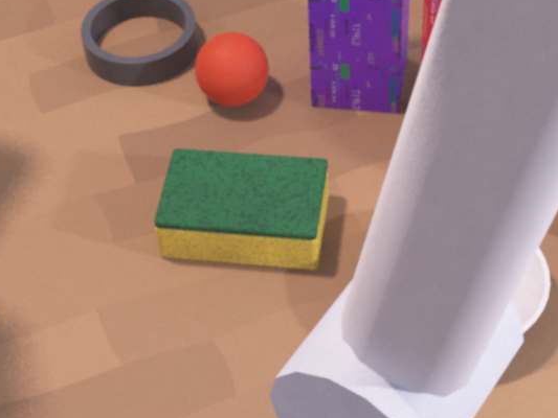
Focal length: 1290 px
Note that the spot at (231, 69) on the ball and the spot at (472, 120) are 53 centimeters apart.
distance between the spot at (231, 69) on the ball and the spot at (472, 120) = 53 centimeters
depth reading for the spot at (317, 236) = 84.8 centimeters
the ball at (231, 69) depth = 93.3 centimeters
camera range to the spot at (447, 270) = 48.1 centimeters
